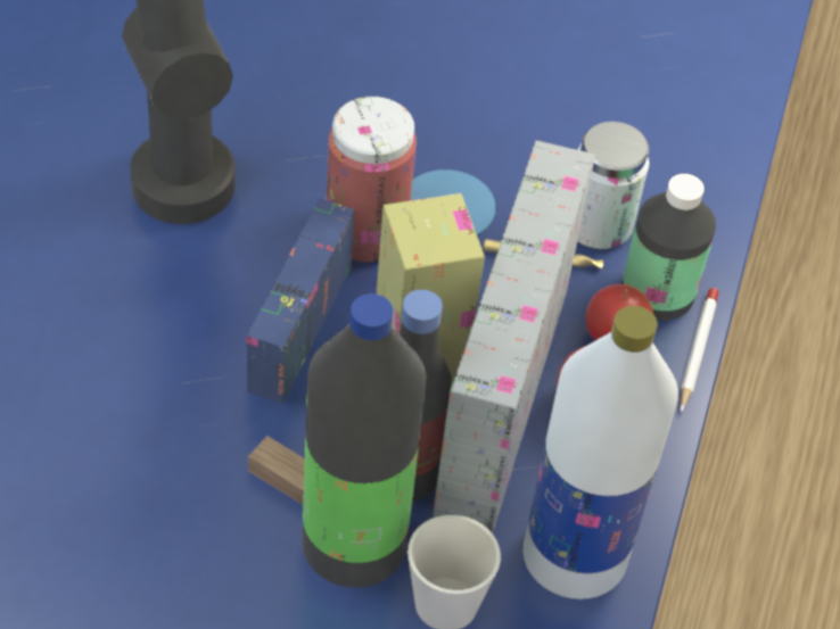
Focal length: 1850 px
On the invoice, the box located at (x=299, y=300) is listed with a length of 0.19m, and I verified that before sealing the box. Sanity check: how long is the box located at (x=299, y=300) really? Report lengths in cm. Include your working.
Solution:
True span: about 19.0 cm, as given
No estimate is needed, so the answer is 19.0 cm.
